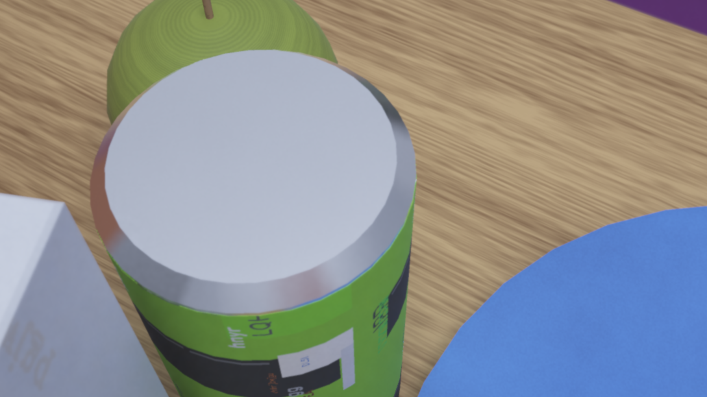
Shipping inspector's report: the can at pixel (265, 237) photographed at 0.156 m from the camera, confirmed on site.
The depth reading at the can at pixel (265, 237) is 0.156 m.
